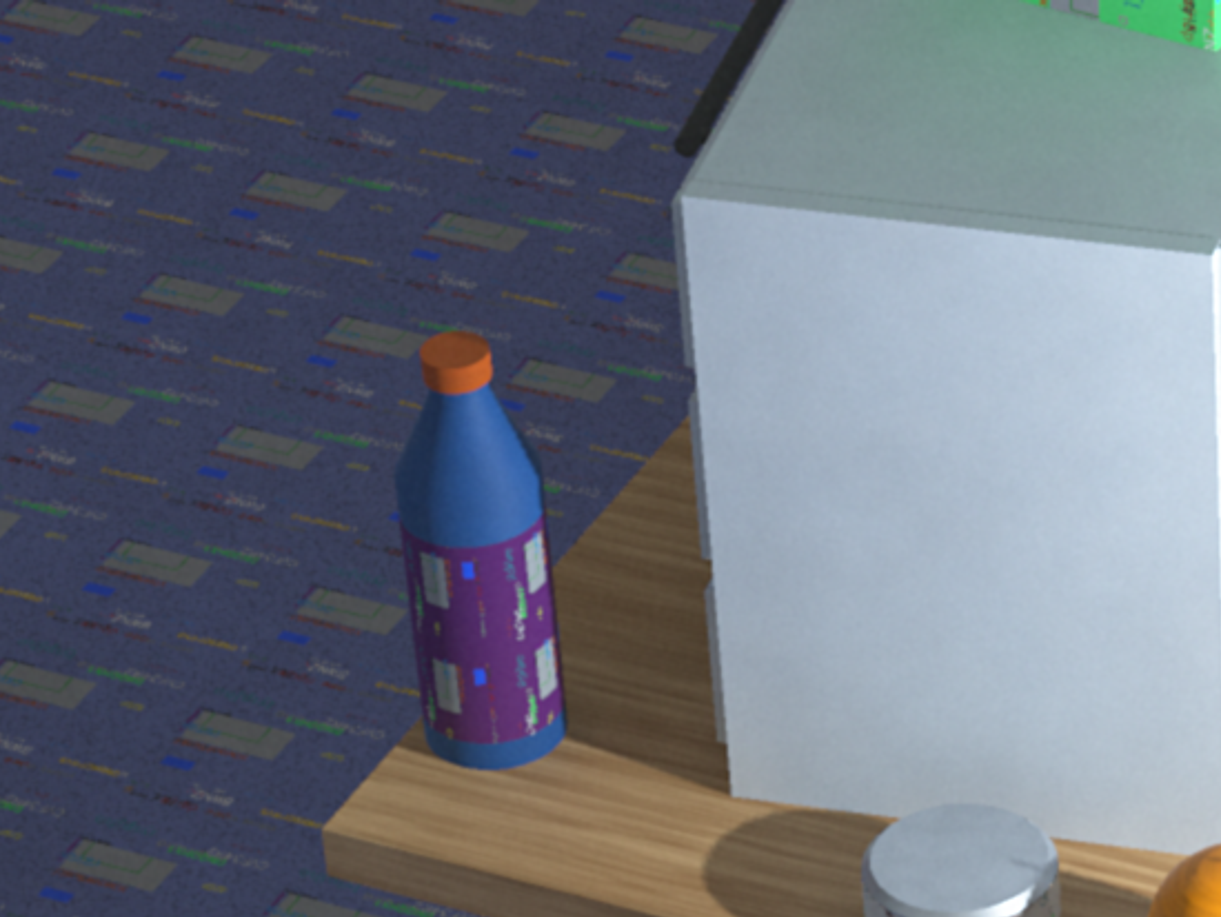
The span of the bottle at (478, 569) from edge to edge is 0.06 meters.
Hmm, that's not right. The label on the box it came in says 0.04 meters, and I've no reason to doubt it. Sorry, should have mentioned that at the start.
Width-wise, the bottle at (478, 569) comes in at 0.04 meters.
